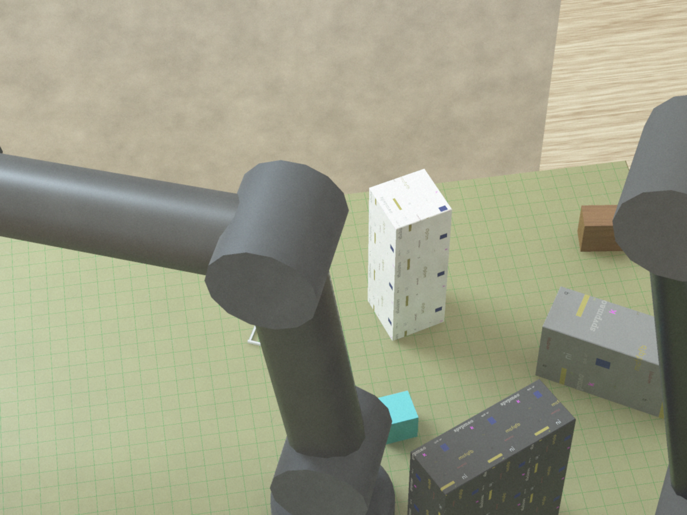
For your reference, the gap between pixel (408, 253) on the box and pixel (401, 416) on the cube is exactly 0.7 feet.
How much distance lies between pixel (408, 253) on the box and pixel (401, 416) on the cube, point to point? The Euclidean distance from pixel (408, 253) on the box to pixel (401, 416) on the cube measures 0.7 feet.
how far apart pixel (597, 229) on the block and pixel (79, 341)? Pixel (597, 229) on the block and pixel (79, 341) are 2.5 feet apart.
